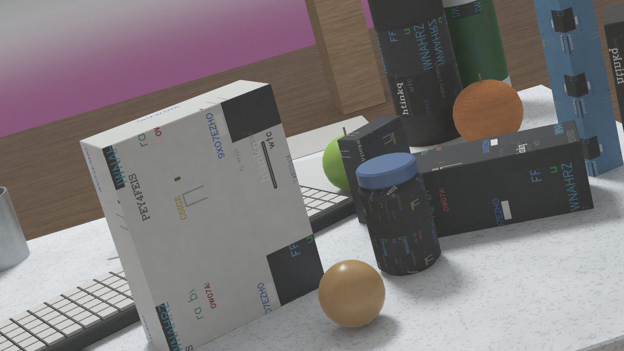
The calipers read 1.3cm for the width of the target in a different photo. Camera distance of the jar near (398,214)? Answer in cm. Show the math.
True size ≈ 5.9 cm
Endpoints: (366, 222), (429, 206)
Size in the image = √((429 − 366)² + (222 − 206)²) = 65 px
Focal length ≈ 1090 px
Depth = focal length × true size / size in the image = 1090 × 5.9 / 65 = 98.9 cm
